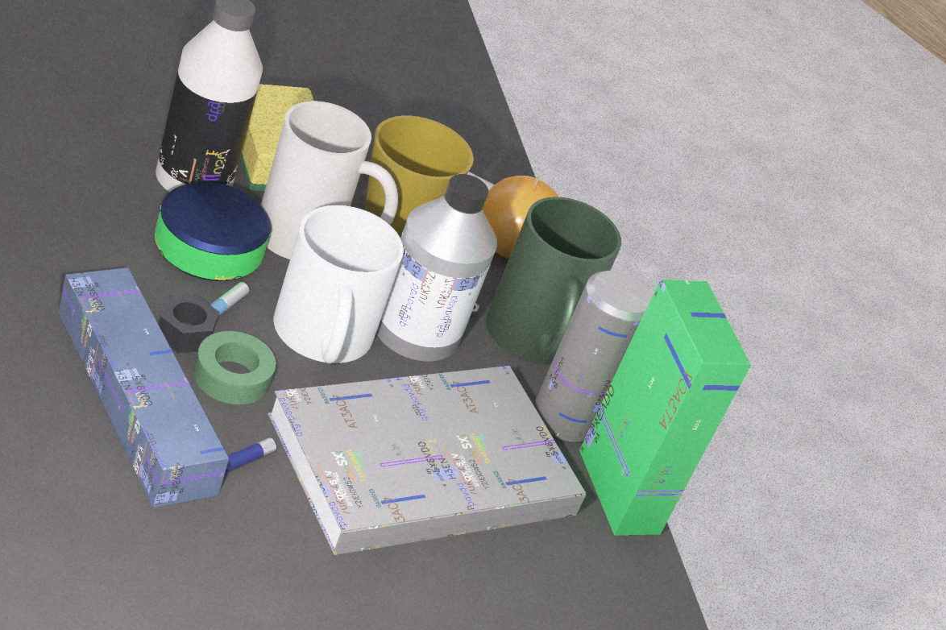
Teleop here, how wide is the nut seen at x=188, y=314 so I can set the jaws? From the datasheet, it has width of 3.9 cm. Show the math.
True span = 3.9 cm (your figure)
Answer: 3.9 cm
